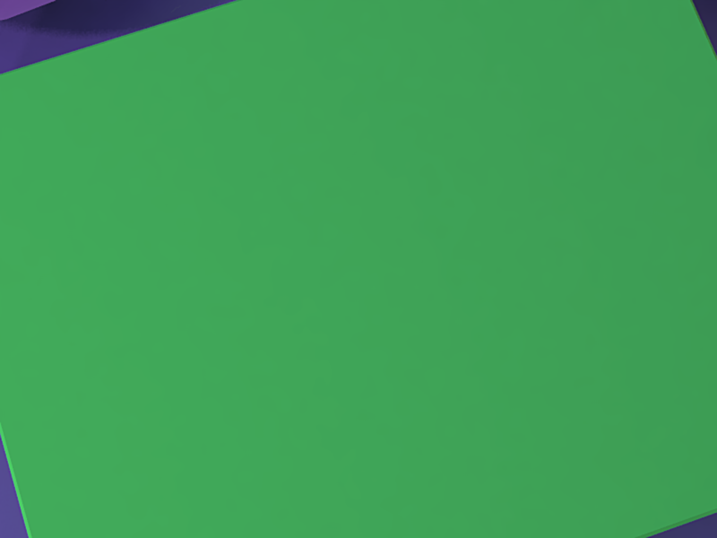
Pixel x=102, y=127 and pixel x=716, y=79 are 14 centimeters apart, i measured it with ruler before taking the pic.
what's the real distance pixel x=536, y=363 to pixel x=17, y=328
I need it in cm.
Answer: 11.3 centimeters
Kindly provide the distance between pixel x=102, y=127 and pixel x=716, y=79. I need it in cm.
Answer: 14 centimeters
